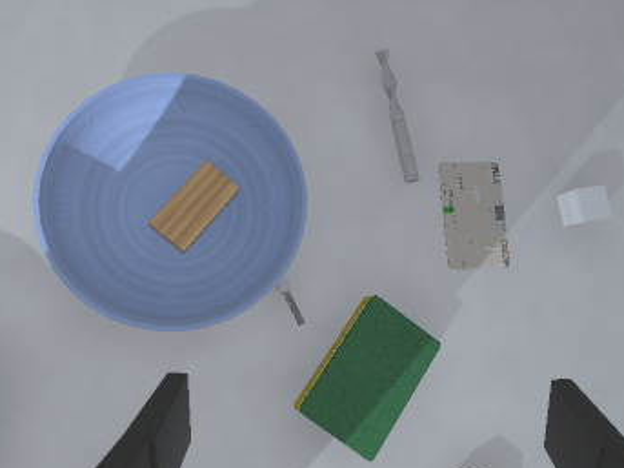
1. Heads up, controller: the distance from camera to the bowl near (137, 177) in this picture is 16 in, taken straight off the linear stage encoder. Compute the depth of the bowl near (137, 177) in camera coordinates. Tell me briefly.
Depth: 16 in.
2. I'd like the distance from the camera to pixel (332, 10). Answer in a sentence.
It's 18.2 in away.
